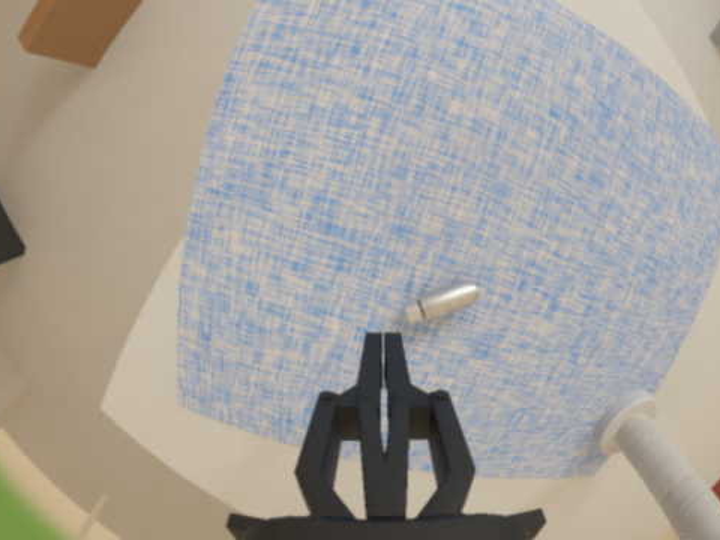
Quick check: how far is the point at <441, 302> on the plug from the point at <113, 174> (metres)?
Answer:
1.404
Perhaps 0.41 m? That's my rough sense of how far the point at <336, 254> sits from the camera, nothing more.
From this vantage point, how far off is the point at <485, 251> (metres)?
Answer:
0.224
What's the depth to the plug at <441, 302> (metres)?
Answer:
0.216
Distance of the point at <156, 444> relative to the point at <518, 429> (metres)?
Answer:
0.411
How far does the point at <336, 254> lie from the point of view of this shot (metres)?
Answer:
0.229
